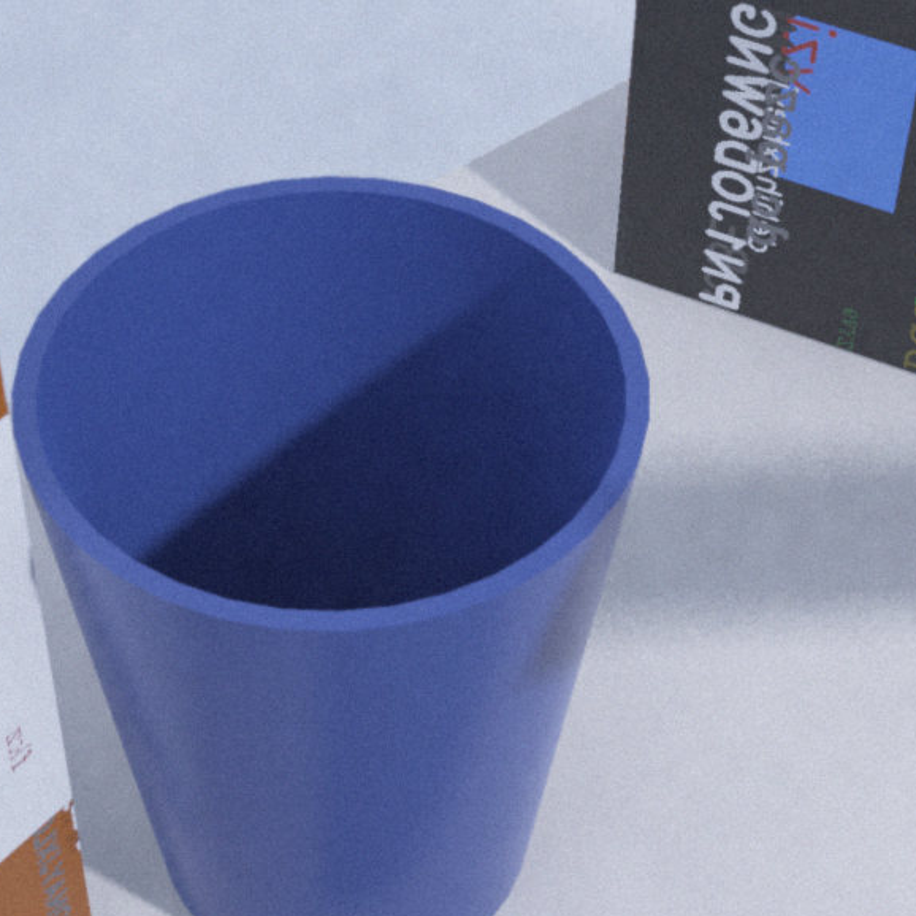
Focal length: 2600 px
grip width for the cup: 2.9 inches
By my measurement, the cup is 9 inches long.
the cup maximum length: 9 inches
